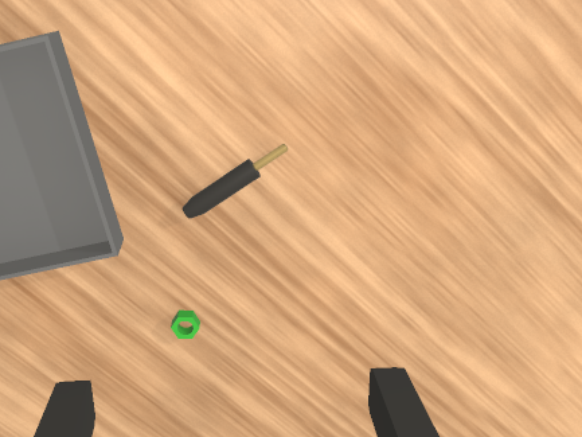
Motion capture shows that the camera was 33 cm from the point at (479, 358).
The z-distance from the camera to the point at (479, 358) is 33 cm.
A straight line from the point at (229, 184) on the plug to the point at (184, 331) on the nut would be 8 cm long.
